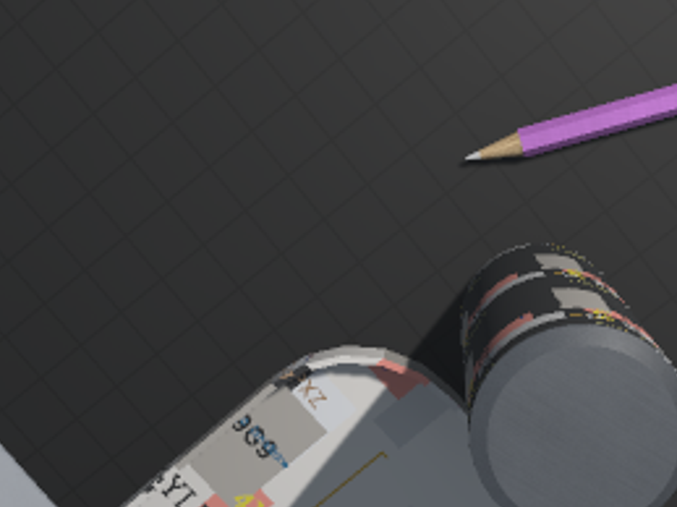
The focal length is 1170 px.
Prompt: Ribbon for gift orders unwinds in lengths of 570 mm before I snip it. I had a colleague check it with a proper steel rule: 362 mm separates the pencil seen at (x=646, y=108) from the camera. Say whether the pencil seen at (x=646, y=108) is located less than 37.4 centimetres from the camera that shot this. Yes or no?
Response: Yes

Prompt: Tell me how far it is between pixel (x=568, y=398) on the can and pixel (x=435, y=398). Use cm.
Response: 13.4 centimetres

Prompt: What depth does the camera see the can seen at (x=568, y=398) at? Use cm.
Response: 25.6 centimetres

